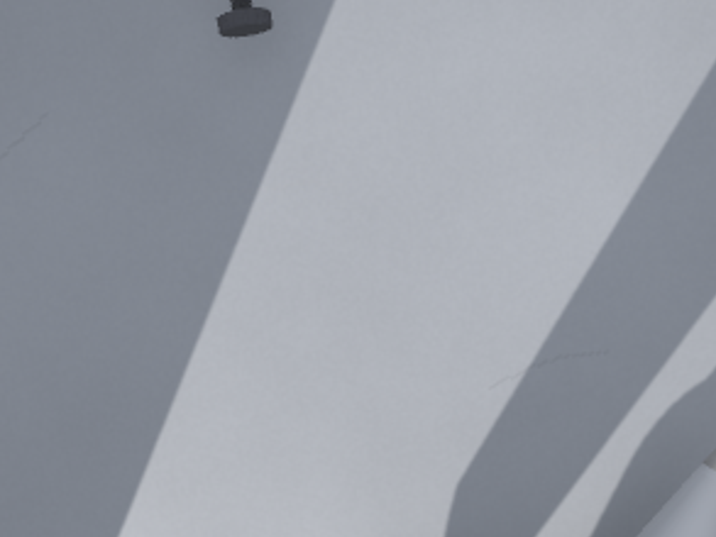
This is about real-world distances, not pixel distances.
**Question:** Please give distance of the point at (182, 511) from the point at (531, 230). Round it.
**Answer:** 6 centimetres

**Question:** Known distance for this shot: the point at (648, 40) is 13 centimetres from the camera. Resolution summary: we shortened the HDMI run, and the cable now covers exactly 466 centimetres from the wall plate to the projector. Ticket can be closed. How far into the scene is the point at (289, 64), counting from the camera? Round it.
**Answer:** 13 centimetres

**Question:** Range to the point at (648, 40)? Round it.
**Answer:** 13 centimetres

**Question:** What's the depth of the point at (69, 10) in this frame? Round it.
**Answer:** 13 centimetres

